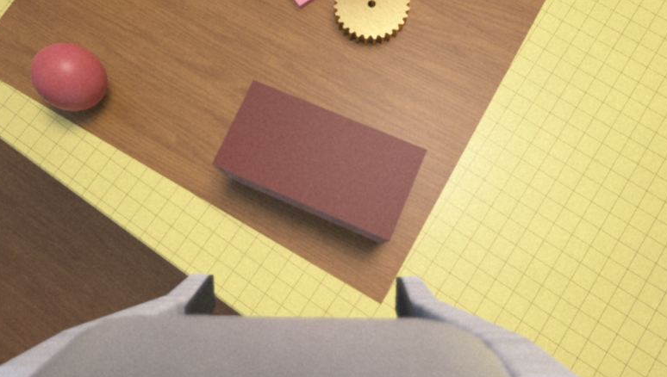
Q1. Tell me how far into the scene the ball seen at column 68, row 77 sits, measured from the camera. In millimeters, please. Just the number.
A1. 246

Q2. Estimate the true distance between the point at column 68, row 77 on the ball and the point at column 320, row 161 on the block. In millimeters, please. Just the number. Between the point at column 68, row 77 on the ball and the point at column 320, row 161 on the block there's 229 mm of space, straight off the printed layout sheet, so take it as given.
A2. 229

